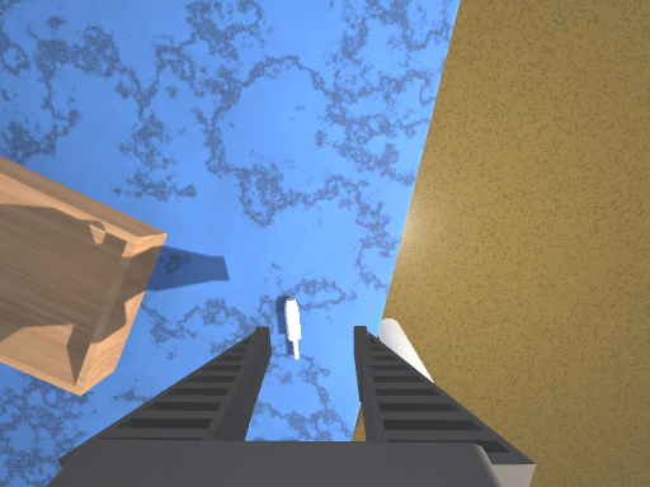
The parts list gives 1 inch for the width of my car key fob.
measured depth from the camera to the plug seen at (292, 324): 7.2 inches
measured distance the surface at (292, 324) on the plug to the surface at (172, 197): 5.2 inches
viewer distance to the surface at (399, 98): 6.7 inches
